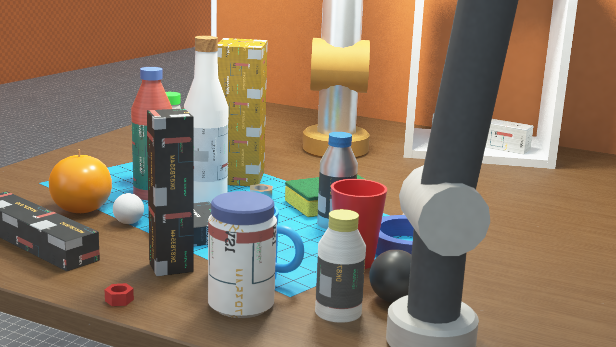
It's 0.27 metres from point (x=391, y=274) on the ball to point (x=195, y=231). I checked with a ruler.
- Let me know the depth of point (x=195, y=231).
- 1.029 metres from the camera.
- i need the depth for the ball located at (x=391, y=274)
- The depth is 0.88 metres.
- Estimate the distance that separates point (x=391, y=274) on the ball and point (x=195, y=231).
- It comes to 0.27 metres.
